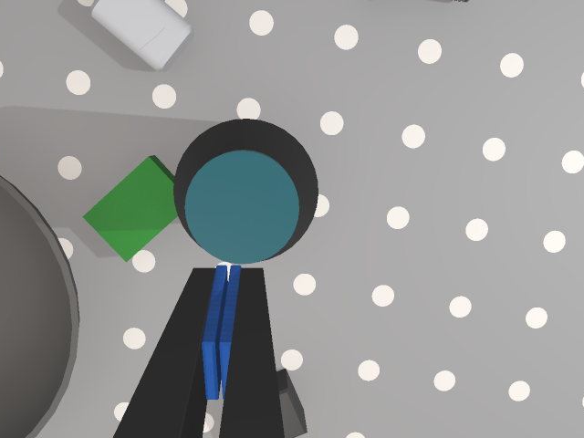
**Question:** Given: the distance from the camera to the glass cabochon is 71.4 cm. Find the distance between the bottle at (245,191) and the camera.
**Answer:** 14.2 cm

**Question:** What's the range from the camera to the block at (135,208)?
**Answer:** 26 cm

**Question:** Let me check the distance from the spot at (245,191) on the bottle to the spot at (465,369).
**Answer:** 21 cm

